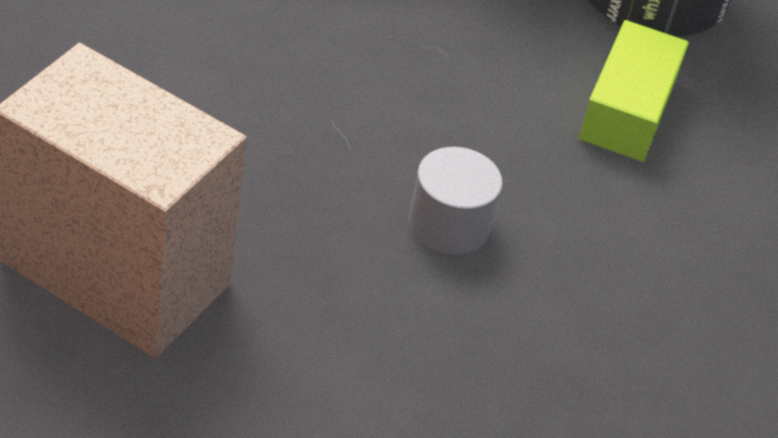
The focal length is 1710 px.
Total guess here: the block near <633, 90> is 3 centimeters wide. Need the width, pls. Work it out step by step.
Distance ~ 78.9 cm
Endpoints: (600, 77), (666, 103)
Apparent size = sqrt((666 - 600)**2 + (103 - 77)**2) = 71 px
Physical size = distance * apparent size / focal length = 78.9 * 71 / 1710 = 3.3 cm
